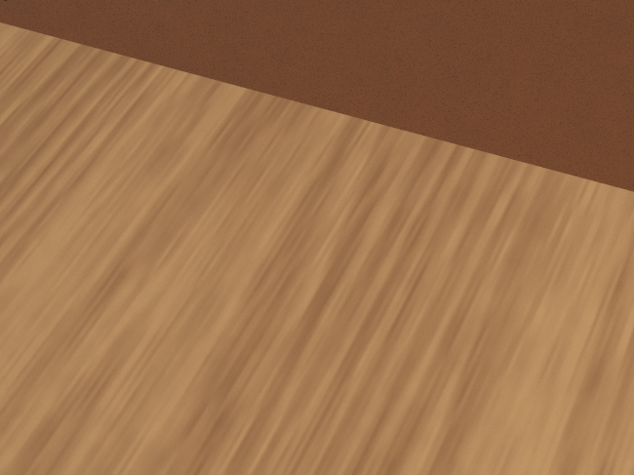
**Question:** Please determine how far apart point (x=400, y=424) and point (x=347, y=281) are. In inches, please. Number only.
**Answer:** 3.6

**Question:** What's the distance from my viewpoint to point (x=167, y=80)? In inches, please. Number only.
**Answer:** 34.5

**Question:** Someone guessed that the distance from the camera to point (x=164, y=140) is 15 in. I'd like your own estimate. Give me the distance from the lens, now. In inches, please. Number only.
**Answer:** 33

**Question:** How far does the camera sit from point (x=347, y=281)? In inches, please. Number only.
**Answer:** 30

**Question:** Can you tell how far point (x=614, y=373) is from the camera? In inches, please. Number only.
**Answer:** 28.4

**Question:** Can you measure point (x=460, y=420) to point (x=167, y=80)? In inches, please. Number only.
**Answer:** 11.1

